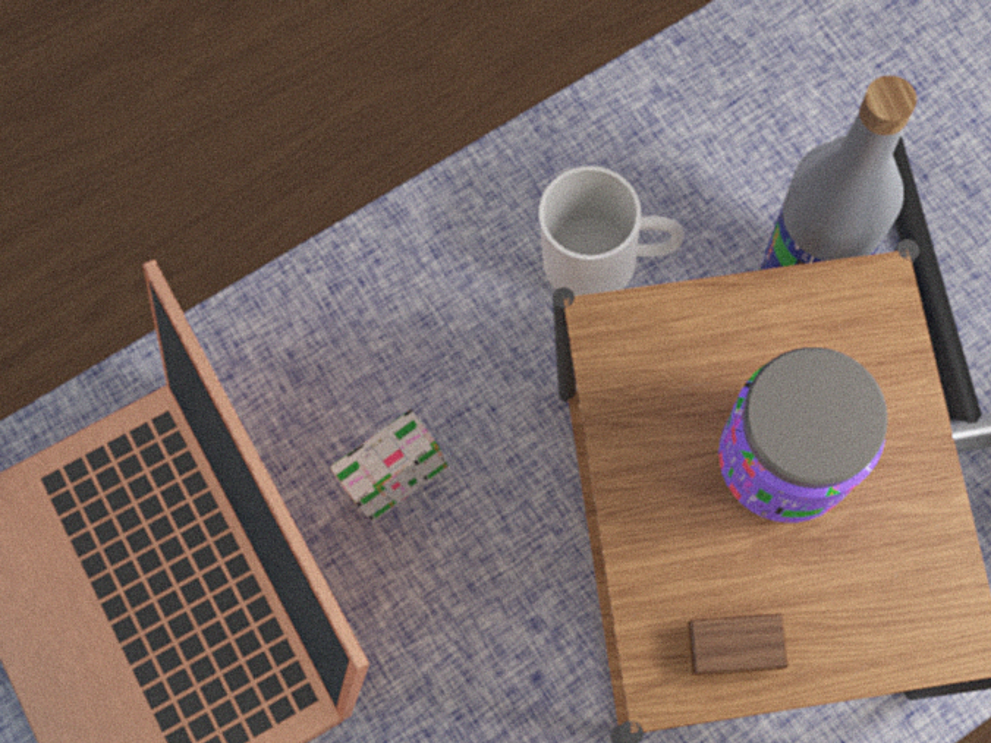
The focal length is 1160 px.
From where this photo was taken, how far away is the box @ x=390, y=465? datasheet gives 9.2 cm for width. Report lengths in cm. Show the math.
Actual span ~ 9.2 cm (from the question)
Edge pixels: (350, 494), (430, 436)
Apparent span = sqrt((430 - 350)**2 + (494 - 436)**2) = 99 px
Distance = focal length * actual span / apparent span = 1160 * 9.2 / 99 = 107.8 cm
